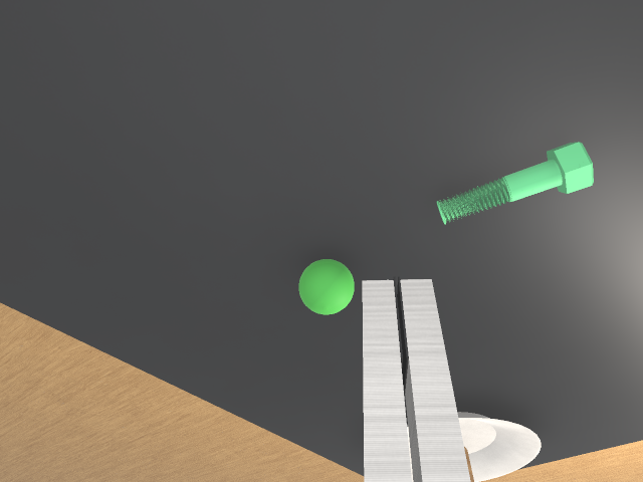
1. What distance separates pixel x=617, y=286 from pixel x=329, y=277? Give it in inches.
6.8
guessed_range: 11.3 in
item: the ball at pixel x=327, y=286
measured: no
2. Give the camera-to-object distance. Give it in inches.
7.2
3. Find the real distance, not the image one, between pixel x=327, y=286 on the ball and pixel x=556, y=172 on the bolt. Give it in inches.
4.4
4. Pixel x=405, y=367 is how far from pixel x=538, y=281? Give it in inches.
5.4
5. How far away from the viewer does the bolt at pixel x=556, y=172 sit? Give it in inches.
5.7
